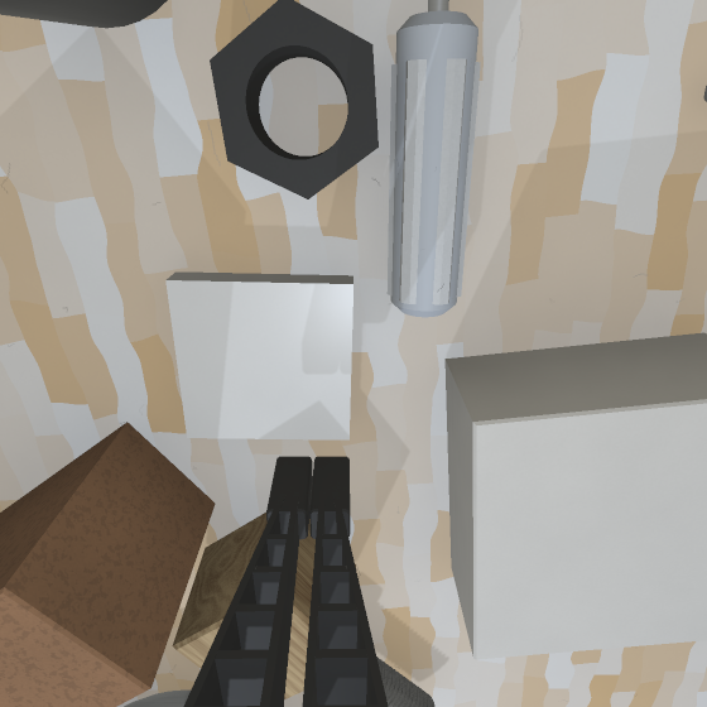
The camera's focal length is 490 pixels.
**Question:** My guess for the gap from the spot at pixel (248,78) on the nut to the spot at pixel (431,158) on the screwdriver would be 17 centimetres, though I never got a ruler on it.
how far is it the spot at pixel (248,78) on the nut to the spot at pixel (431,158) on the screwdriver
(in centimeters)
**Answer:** 4.8

